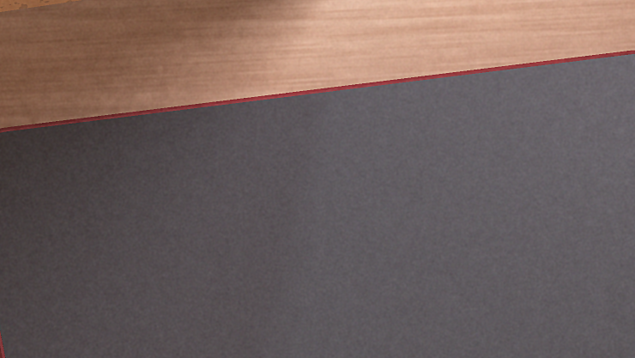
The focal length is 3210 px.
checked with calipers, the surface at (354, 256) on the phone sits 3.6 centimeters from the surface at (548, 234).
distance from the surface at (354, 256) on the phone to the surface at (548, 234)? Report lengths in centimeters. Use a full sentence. Measured point to point, the surface at (354, 256) on the phone and the surface at (548, 234) are 3.6 centimeters apart.
